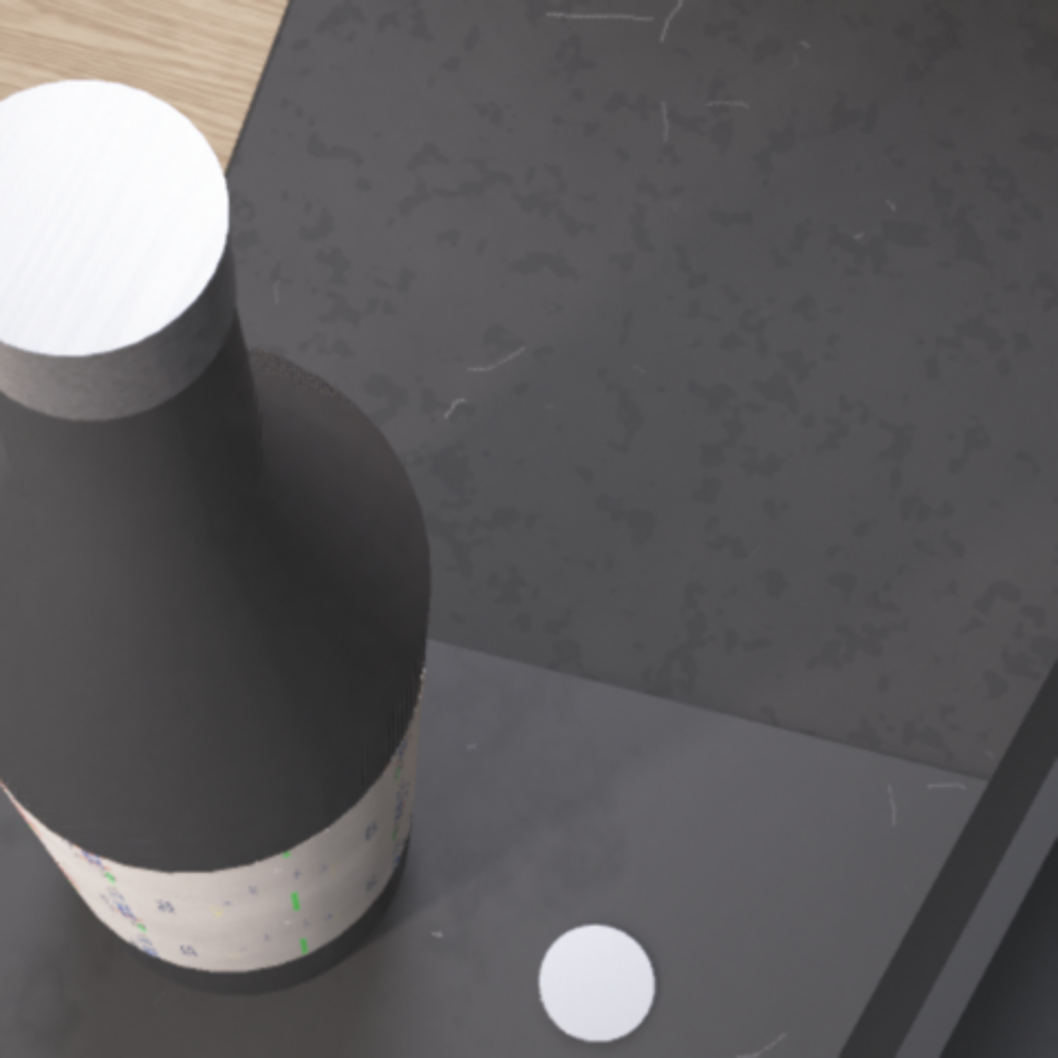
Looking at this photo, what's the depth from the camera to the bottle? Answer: Maybe 0.272 meters.
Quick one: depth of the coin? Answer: 0.49 meters.
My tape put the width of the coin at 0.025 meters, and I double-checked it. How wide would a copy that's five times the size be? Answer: That comes to 0.125 meters.
